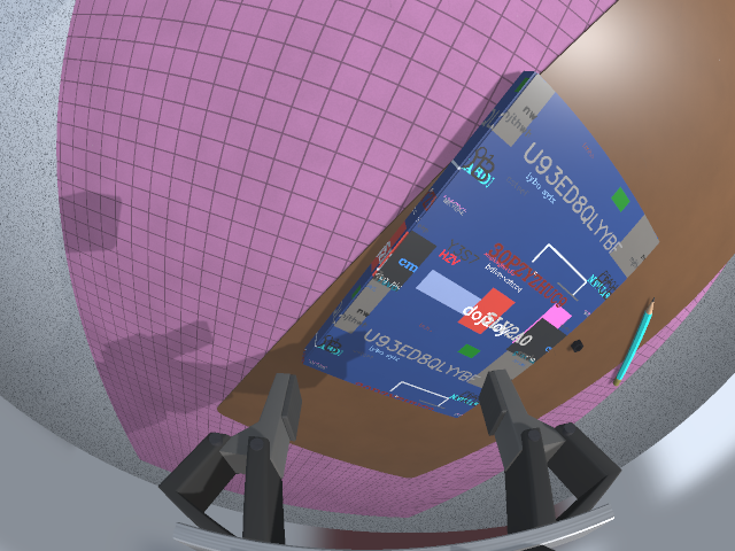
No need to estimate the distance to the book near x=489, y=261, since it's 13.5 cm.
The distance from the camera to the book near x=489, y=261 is 13.5 cm.
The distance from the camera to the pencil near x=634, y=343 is 18.5 cm.
